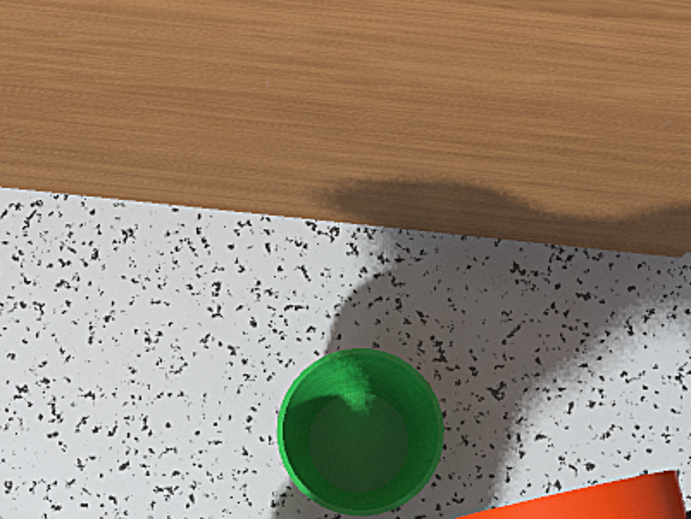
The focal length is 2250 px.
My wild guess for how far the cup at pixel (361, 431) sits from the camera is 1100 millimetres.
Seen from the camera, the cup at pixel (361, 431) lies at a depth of 1249 millimetres.
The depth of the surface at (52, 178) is 1227 millimetres.
